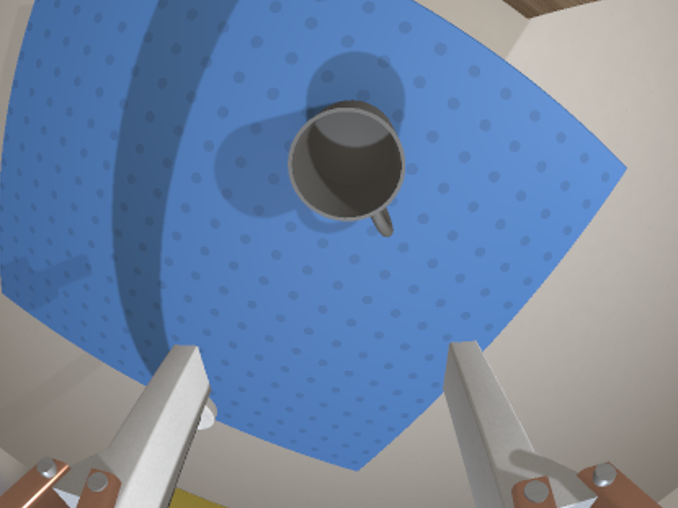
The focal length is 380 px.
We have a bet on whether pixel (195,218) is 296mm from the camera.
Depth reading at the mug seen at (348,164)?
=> Approx. 366mm.
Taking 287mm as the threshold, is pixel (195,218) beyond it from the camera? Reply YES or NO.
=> YES.
